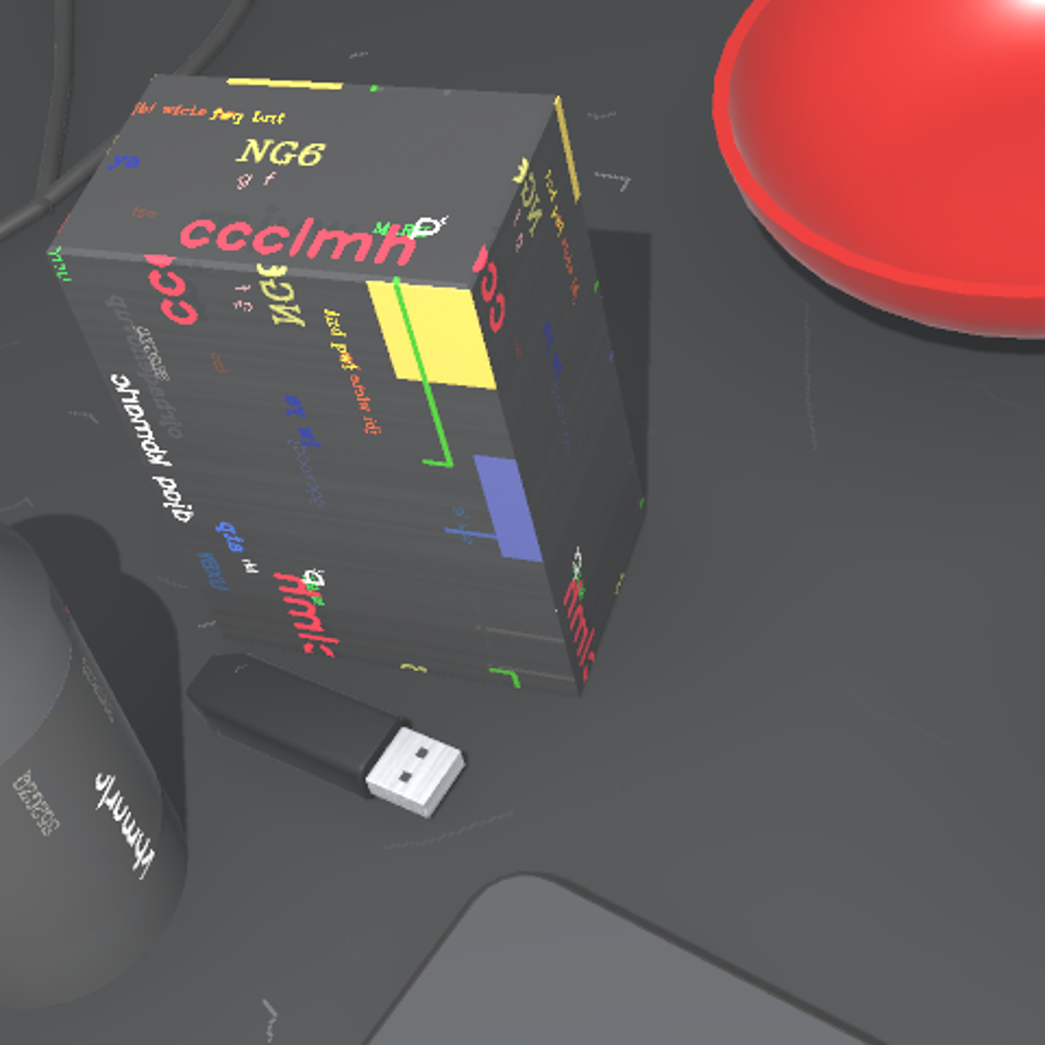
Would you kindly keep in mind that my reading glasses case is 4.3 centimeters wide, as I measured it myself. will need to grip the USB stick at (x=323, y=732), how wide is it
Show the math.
Distance: about 37.3 cm
Edges: (306, 771), (340, 693)
Size in pixels = sqrt((340 - 306)^2 + (771 - 693)^2) = 85 px
Focal length: about 2170 px
Physical size = distance * size in pixels / focal length = 37.3 * 85 / 2170 = 1.5 cm
